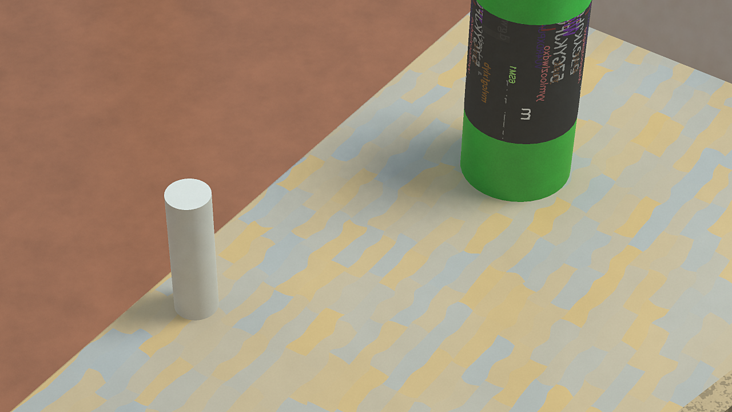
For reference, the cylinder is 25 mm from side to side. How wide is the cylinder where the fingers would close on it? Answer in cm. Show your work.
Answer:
Real size ≈ 2.5 cm, as given
Answer: 2.5 cm
